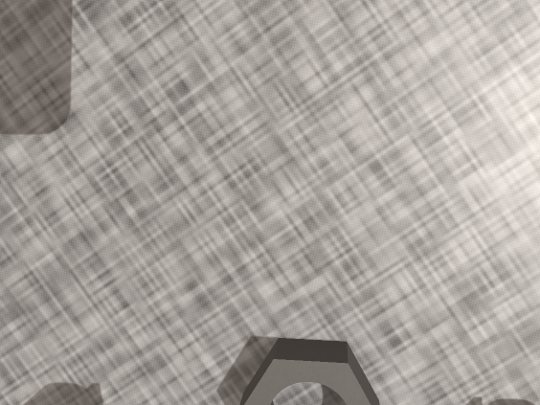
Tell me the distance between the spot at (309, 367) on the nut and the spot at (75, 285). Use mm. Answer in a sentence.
The 3D distance between the spot at (309, 367) on the nut and the spot at (75, 285) comes to 56 mm.
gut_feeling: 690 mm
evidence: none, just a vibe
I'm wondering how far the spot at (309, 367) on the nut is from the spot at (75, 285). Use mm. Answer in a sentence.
The direct distance between the spot at (309, 367) on the nut and the spot at (75, 285) works out to 56 mm.
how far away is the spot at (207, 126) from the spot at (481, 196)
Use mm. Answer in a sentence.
A string stretched from the spot at (481, 196) to the spot at (207, 126) would measure 59 mm.
